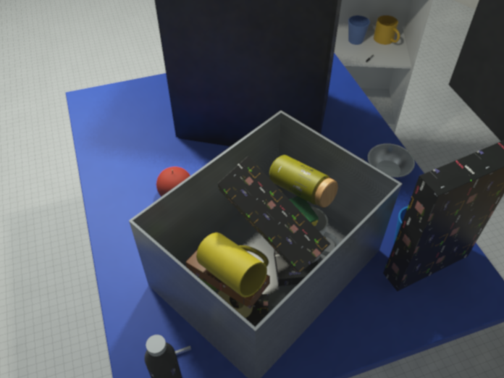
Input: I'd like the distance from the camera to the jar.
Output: 96 centimetres.
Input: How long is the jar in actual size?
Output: 14 centimetres.
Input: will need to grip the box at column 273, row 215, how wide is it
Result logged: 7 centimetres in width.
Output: 7 centimetres.
